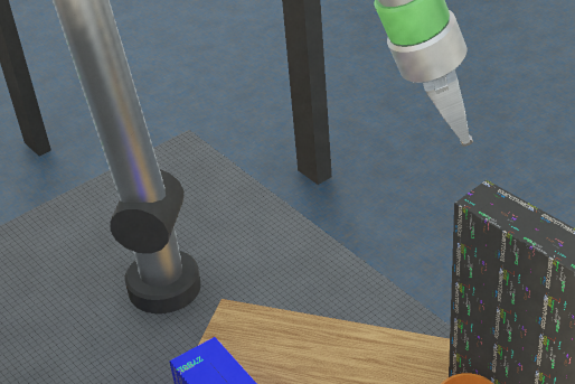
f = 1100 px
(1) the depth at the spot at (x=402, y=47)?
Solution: 1.19m
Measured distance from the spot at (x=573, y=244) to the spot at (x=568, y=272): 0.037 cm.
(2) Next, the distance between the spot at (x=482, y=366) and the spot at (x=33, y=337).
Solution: 0.615m
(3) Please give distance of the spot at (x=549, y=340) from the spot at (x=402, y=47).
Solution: 0.353m
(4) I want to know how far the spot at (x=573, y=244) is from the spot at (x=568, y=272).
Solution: 0.037 cm can't be right. It looks like about 0.037m.
